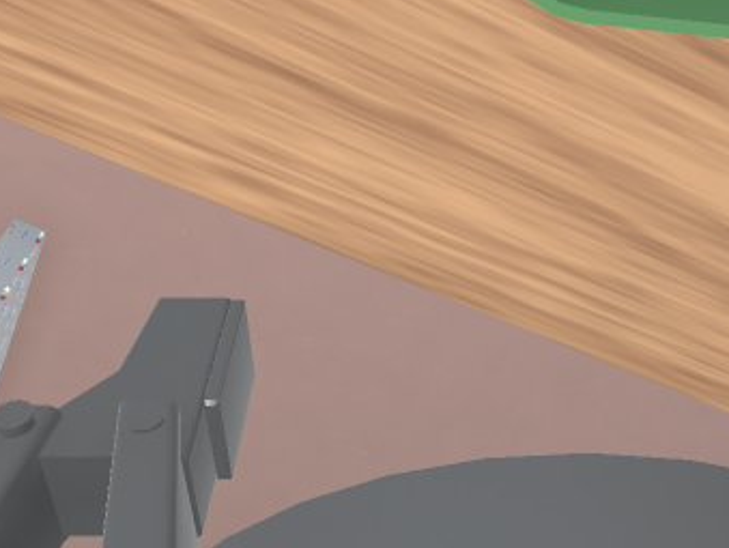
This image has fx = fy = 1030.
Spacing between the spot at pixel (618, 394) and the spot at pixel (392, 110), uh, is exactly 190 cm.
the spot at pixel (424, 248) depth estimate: 57.5 cm.
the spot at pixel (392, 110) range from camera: 52.5 cm.
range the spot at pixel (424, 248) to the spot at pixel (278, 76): 12.8 cm.
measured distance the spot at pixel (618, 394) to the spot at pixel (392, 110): 190 cm.
